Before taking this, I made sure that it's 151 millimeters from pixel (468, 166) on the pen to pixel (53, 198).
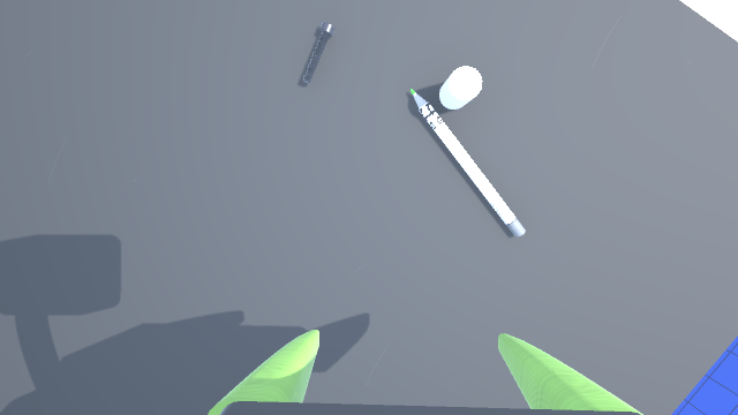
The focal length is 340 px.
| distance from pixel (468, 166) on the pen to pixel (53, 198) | 151 millimeters |
